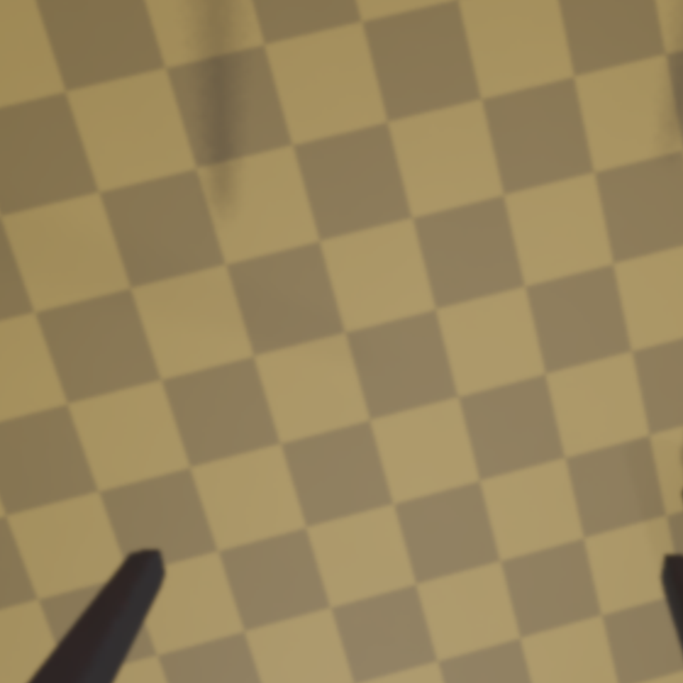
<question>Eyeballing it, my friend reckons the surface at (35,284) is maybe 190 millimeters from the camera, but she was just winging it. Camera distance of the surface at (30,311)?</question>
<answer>Approximately 133 millimeters.</answer>
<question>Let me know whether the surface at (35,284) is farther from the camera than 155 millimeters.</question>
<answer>No.</answer>
